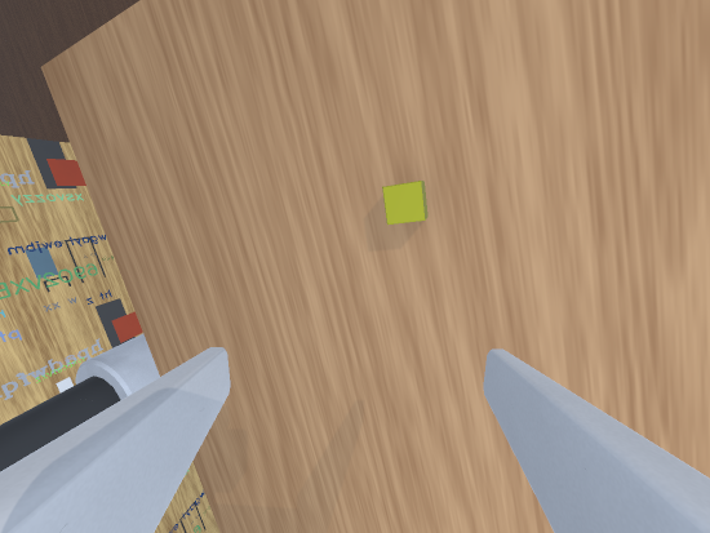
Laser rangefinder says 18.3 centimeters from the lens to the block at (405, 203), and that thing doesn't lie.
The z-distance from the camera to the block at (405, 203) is 18.3 centimeters.
